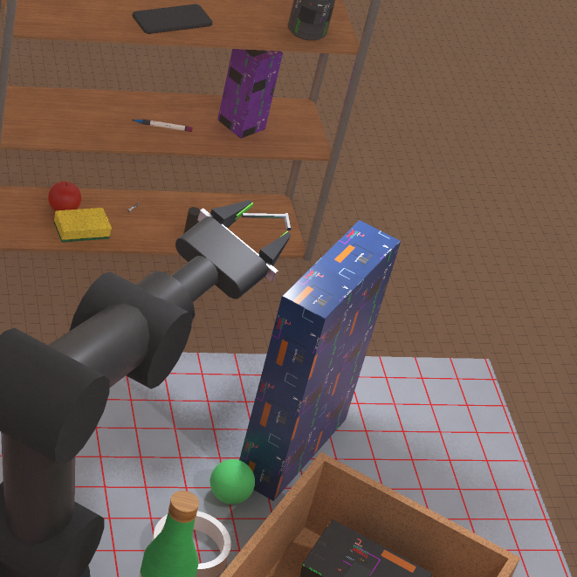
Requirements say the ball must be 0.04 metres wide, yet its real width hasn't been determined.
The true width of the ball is 0.05 metres.
